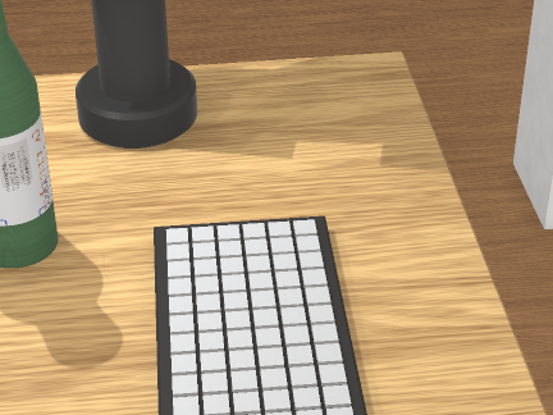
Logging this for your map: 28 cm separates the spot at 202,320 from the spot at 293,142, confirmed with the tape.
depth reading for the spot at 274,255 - 102 cm
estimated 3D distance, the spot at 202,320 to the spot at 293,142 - 28 cm
